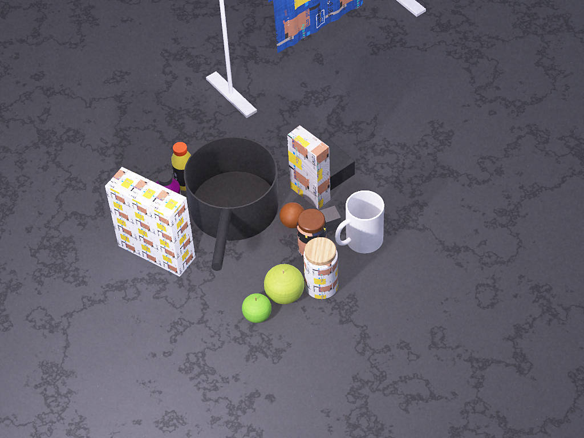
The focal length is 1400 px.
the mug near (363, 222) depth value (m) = 2.9
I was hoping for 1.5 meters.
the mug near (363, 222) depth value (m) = 2.9
